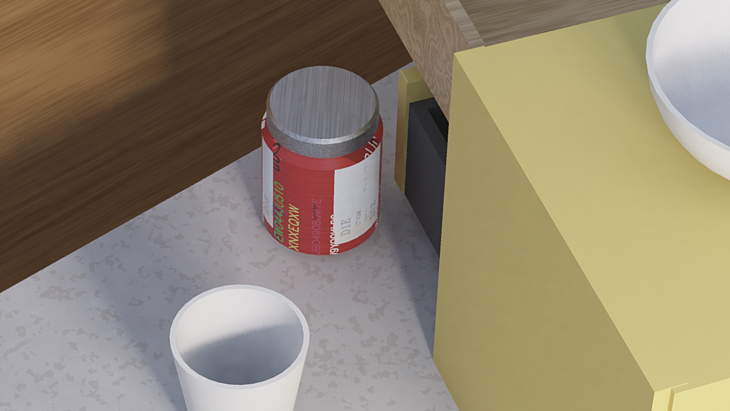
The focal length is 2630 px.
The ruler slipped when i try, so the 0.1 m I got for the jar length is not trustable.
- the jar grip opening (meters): 0.07
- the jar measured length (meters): 0.11
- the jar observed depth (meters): 1.49
